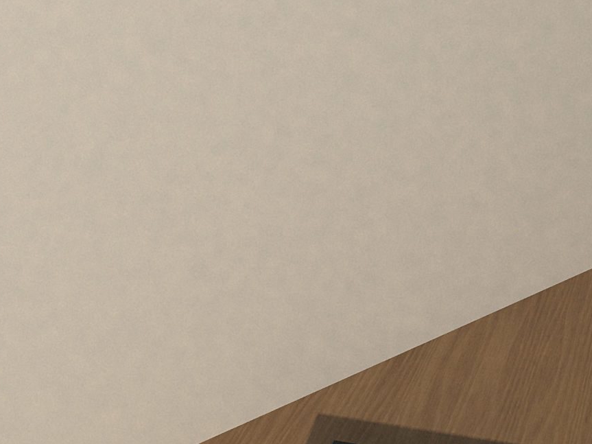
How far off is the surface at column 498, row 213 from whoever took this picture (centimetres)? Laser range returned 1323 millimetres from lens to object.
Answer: 132.3cm
